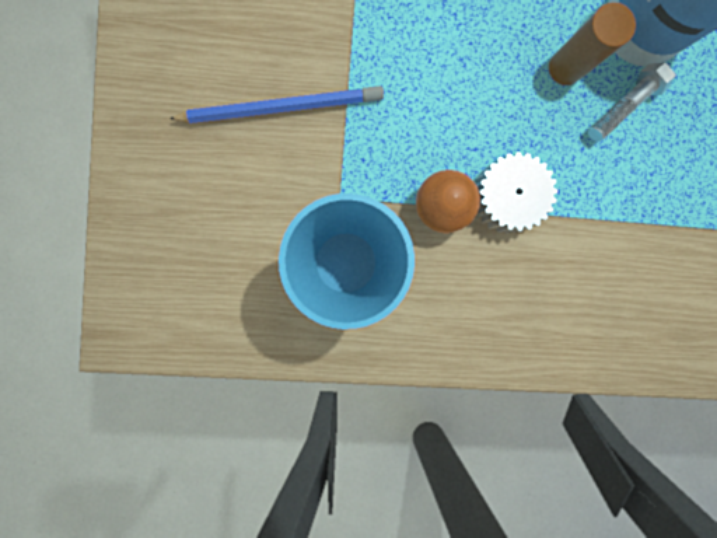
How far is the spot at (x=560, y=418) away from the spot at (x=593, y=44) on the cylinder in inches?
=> 44.2 inches
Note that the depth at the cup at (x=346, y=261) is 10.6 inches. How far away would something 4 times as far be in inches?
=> 42.4 inches
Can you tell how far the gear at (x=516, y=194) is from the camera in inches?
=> 10 inches
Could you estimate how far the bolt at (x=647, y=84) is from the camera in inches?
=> 10.4 inches
